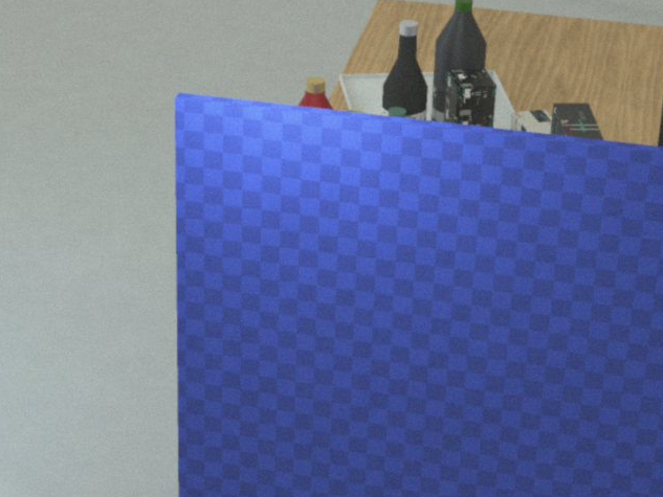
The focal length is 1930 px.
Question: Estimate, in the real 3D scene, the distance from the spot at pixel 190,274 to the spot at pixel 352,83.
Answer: 1.13 metres.

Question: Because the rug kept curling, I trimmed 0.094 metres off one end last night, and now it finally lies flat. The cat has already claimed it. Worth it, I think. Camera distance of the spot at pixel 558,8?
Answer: 5.91 metres.

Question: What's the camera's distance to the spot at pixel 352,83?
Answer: 3.71 metres.

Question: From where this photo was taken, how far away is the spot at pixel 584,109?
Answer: 3.08 metres.

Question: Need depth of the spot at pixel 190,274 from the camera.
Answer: 2.66 metres.

